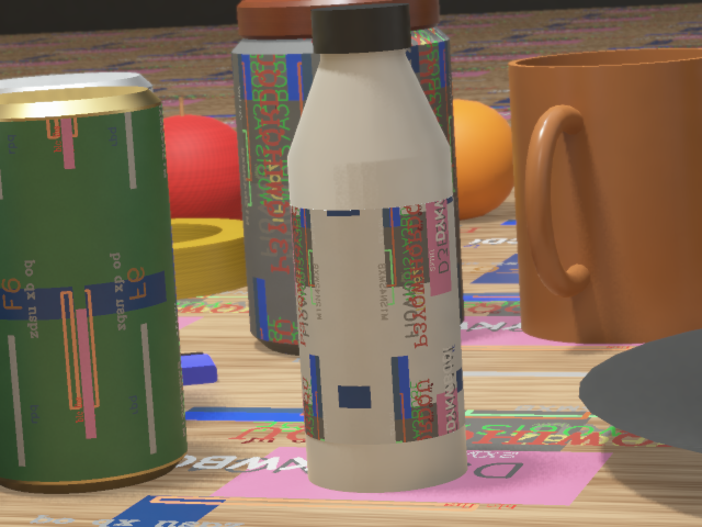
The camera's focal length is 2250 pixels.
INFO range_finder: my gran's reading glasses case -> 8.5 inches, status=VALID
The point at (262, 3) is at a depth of 34.6 inches.
